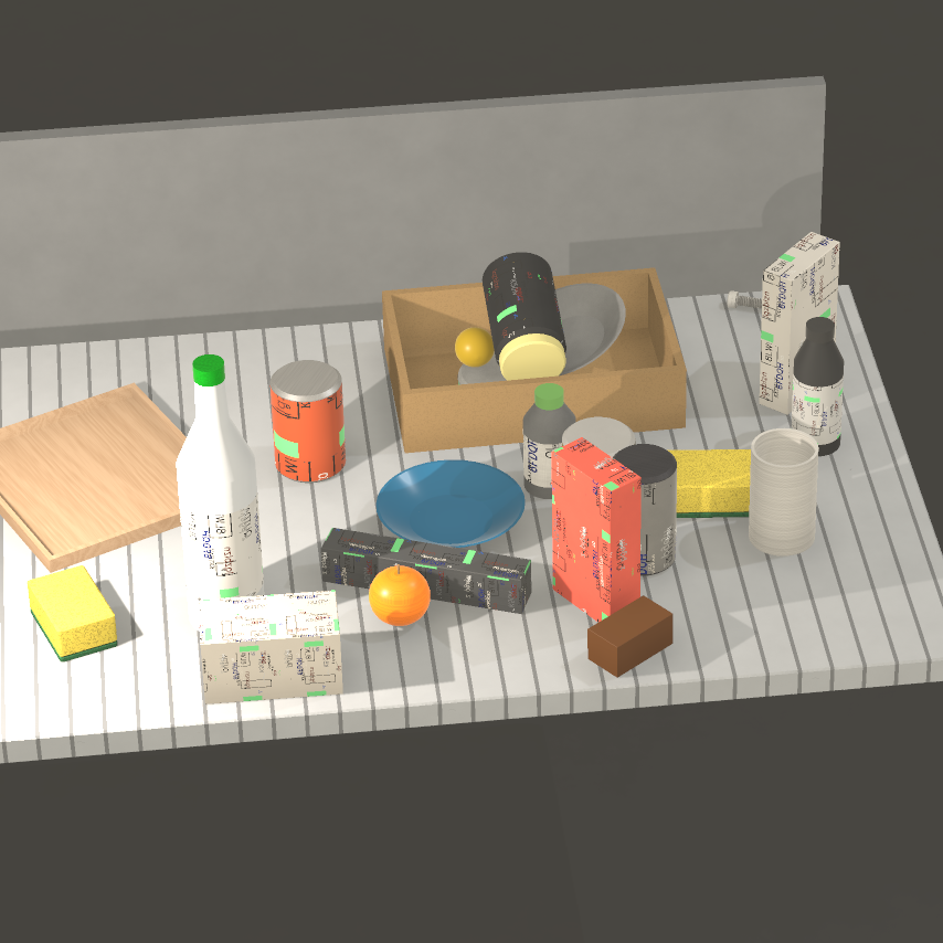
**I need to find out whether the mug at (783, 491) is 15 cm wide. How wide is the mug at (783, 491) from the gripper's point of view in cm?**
7 centimeters

